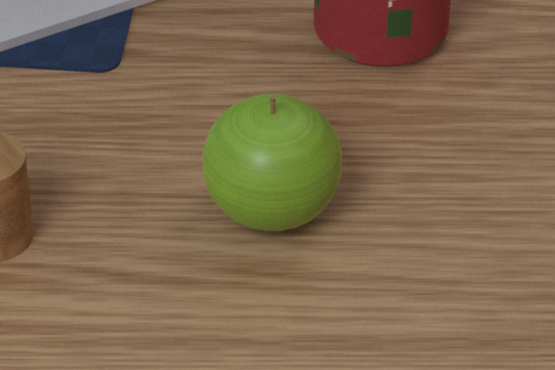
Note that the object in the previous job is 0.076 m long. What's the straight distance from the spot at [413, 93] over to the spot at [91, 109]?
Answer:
About 0.18 m.
